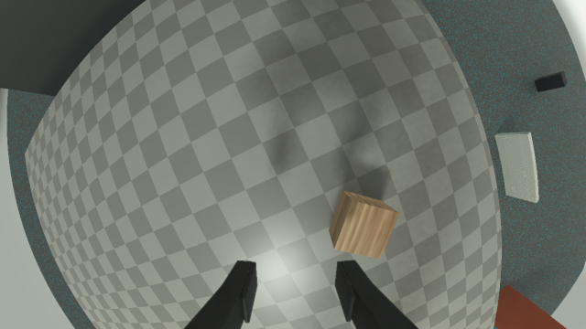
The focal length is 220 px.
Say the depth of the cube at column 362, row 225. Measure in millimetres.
141
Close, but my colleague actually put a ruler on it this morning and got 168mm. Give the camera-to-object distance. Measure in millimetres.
168
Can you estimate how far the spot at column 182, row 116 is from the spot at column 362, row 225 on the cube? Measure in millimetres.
211
